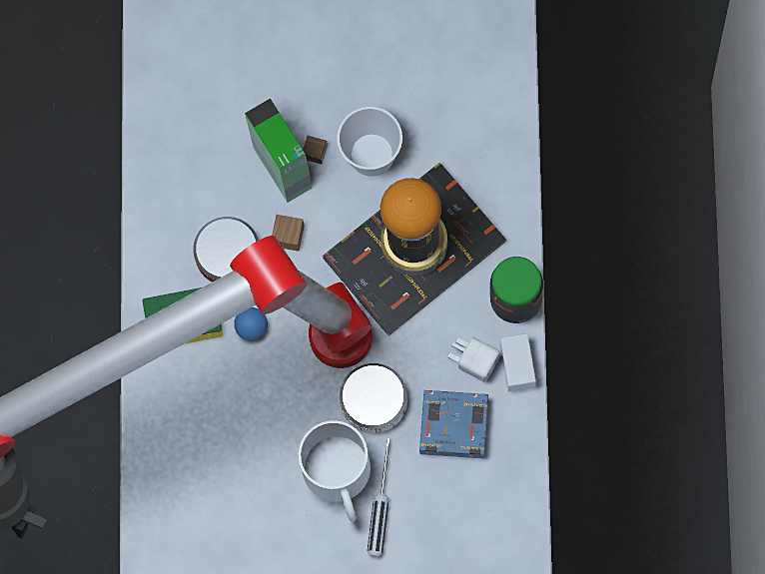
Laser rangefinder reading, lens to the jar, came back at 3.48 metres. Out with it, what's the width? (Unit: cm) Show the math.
Distance from the camera ≈ 348.0 cm (given)
Edge pixels: (490, 289), (542, 289)
Apparent span = 542 - 490 = 52 px
Focal length ≈ 3350 px
True span = distance from the camera * apparent span / focal length = 348.0 * 52 / 3350 = 5.4 cm
